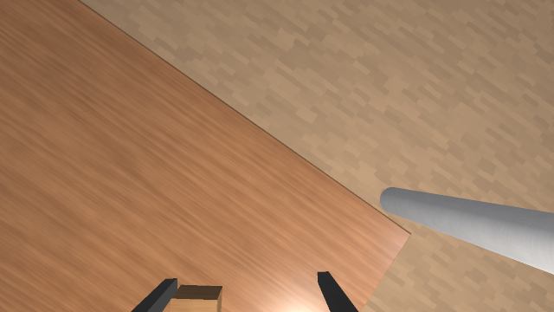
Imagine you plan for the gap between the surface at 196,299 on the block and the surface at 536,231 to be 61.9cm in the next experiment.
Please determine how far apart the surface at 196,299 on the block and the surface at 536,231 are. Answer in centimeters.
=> 48.4
